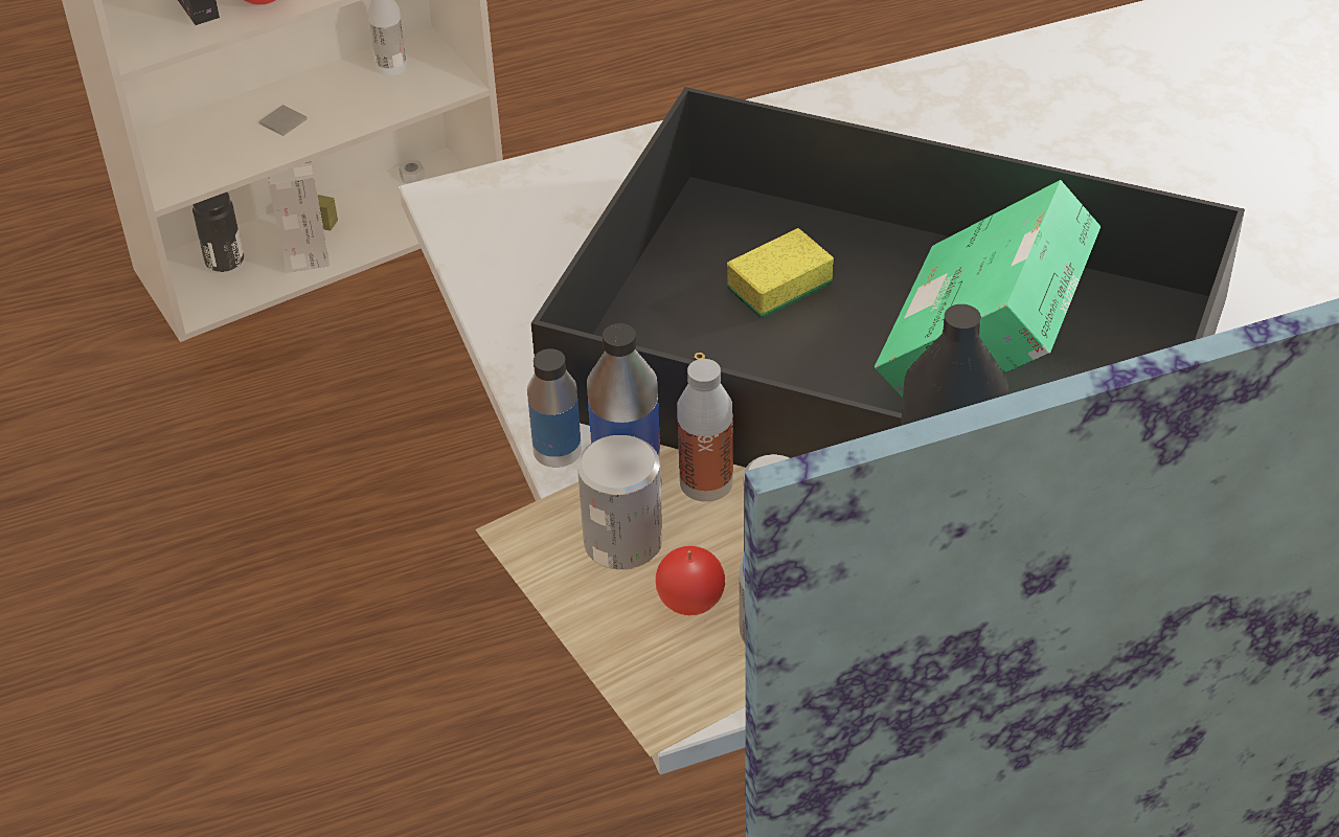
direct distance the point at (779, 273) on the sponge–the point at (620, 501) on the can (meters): 0.4
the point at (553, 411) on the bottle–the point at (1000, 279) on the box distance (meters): 0.44
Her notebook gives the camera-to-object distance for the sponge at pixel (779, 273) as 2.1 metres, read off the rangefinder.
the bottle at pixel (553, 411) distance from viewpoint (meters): 1.92
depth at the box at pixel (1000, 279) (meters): 1.93
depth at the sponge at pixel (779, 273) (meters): 2.1
